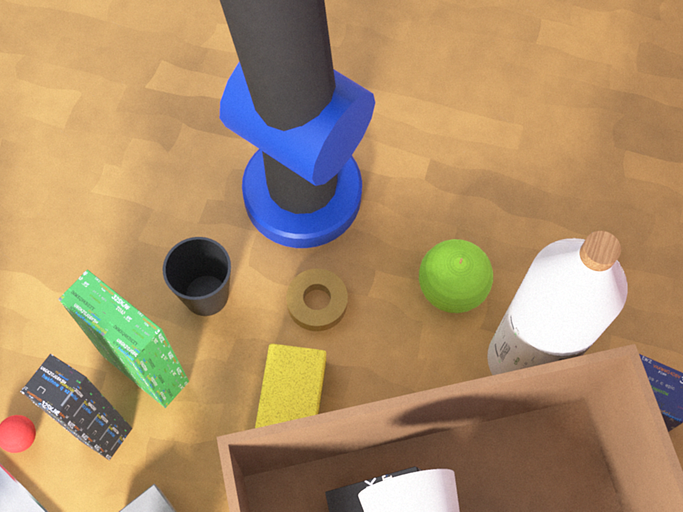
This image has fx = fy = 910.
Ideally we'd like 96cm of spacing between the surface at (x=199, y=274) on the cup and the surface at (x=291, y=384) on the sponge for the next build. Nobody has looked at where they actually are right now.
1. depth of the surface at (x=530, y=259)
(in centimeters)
107.3
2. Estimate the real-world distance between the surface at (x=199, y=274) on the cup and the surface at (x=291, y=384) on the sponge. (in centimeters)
17.8
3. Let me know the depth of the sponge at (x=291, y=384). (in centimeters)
97.3
